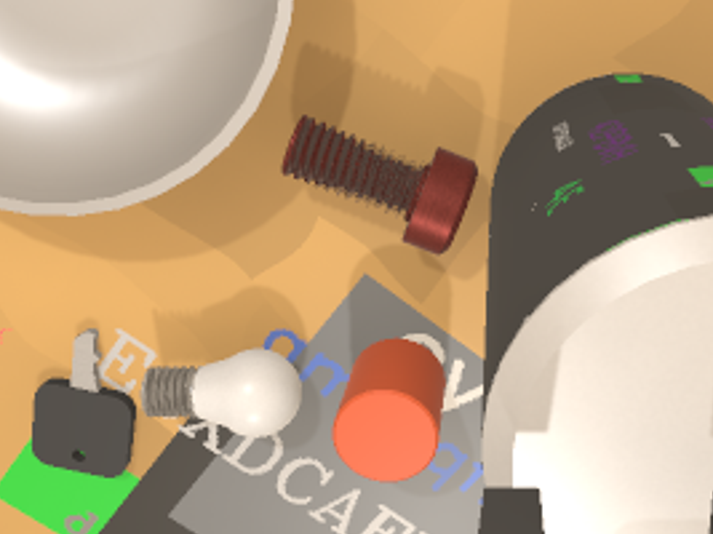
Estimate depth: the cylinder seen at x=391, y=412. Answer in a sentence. The camera is 21.7 centimetres from the cylinder seen at x=391, y=412.
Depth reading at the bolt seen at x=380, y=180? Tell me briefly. Somewhere near 21.1 centimetres.
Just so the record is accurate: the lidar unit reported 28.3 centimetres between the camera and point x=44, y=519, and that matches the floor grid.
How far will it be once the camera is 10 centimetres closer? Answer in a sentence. Going by the figure you gave, it's 18.3 centimetres.
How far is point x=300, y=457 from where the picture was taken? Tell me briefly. Depth: 26.2 centimetres.
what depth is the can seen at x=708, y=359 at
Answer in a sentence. That's 10.3 centimetres.
